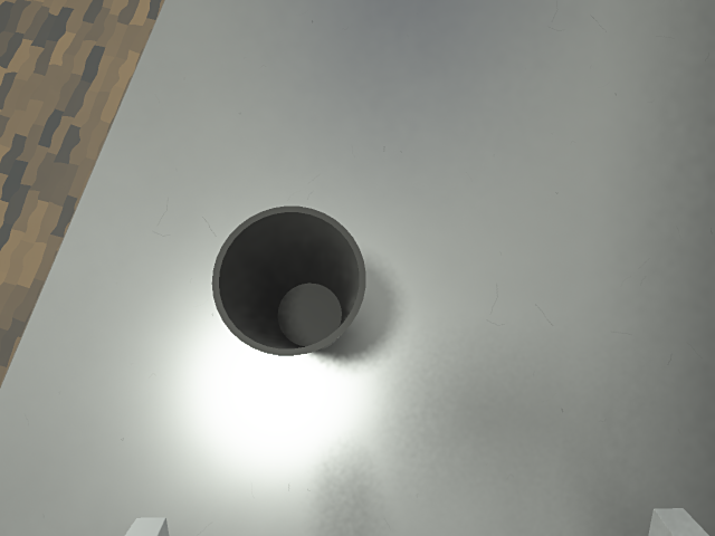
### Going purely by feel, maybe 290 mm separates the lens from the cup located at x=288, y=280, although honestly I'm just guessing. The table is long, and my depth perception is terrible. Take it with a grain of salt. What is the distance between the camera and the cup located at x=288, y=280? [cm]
31.9

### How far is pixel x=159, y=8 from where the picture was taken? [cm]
137.5

